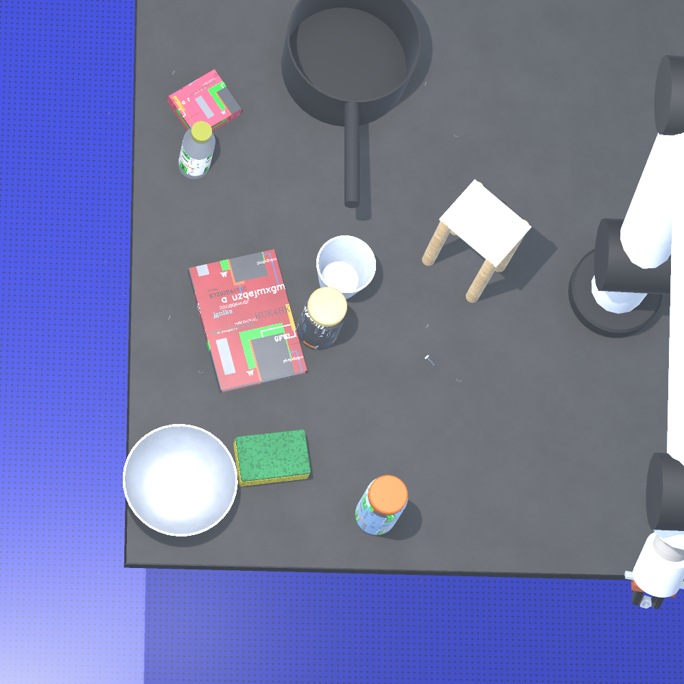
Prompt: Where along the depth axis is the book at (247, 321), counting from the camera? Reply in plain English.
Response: The scene depth at the book at (247, 321) is 14.8 ft.

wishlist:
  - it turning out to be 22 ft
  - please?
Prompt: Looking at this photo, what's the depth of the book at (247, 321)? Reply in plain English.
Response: Along the camera's viewing axis, the book at (247, 321) is 14.8 ft out.

